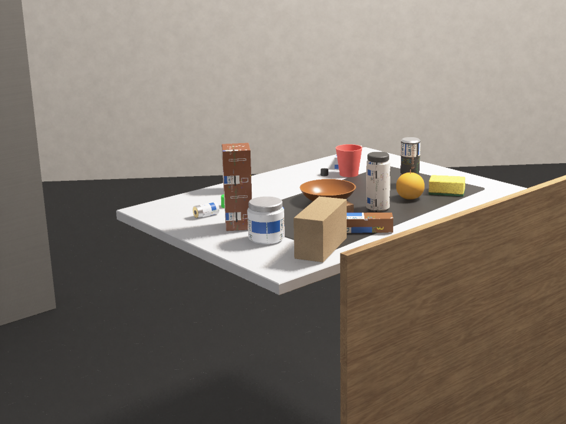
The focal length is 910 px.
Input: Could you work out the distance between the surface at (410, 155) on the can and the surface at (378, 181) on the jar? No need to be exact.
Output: 23 centimeters
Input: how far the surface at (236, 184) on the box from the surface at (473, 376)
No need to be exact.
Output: 71 centimeters
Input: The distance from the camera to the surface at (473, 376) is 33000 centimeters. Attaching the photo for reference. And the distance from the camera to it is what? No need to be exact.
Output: That 33000 centimeters doesn't fit this picture. I'd estimate 209 centimeters.
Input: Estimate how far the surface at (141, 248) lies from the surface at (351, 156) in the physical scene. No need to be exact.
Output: 240 centimeters
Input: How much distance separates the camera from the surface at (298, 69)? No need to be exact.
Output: 585 centimeters
